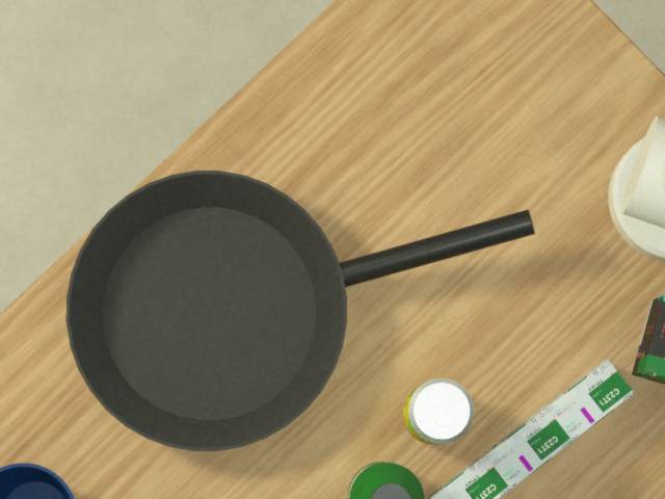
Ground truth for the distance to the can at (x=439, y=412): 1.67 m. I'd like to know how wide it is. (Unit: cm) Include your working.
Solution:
Distance from the camera = 167.0 cm (as stated)
Edges: (403, 411), (473, 411)
Apparent size = 473 - 403 = 70 px
Focal length ≈ 2060 px
Physical size = distance from the camera · apparent size / focal length = 167.0 · 70 / 2060 = 5.7 cm
